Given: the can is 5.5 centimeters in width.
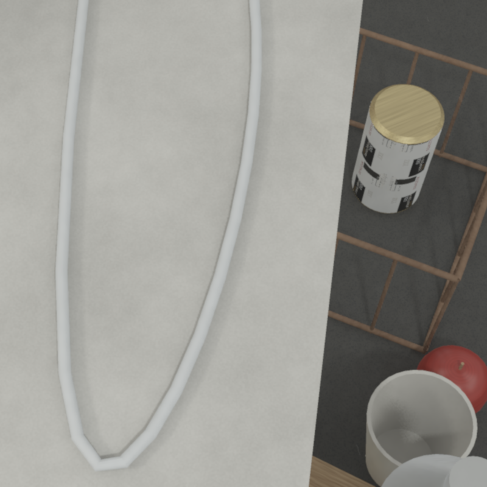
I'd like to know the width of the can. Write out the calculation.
True size ≈ 5.5 cm (given)
There's nothing to calculate: the width is 5.5 cm.
